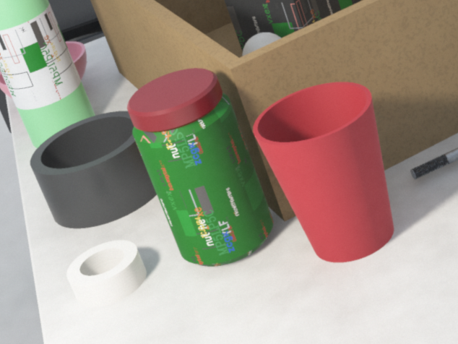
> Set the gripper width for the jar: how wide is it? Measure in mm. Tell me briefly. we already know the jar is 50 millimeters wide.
It's 50 millimeters.
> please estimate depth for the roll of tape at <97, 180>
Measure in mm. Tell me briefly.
Depth: 744 millimeters.
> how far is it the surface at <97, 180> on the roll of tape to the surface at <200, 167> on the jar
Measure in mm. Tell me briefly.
Straight line: 118 millimeters.
